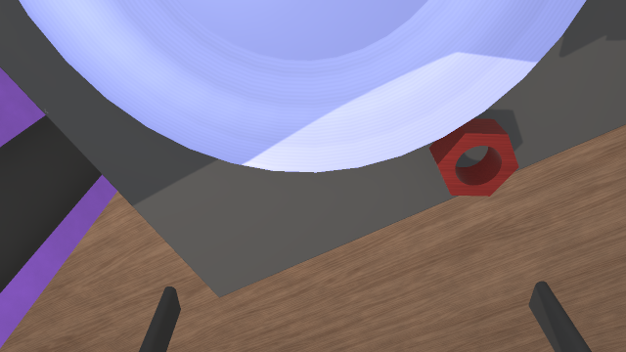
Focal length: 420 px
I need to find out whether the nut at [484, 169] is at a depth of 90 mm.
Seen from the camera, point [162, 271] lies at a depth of 1205 mm.
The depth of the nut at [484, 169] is 242 mm.
